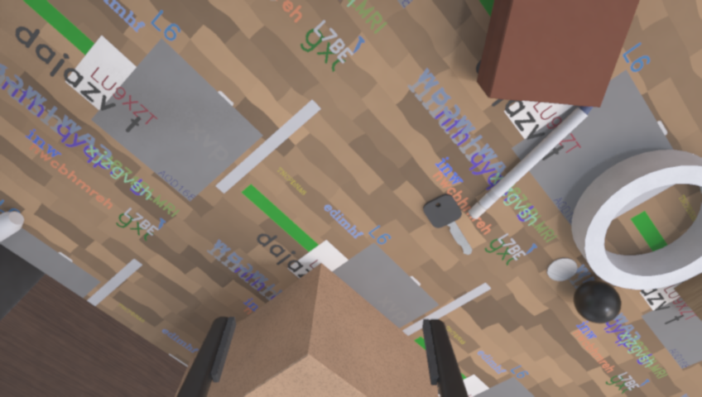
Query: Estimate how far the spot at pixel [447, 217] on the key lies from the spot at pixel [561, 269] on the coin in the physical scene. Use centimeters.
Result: 10.4 centimetres.
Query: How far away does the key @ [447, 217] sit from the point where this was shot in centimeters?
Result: 32.9 centimetres.
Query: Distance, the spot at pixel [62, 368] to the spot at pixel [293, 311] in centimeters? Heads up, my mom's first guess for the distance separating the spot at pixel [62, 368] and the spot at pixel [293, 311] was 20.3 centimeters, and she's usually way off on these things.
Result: 198.3 centimetres.
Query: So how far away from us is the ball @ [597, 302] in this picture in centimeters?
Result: 33.3 centimetres.
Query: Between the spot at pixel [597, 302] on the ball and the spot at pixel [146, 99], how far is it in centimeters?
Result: 34.9 centimetres.
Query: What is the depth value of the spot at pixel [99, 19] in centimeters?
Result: 27 centimetres.
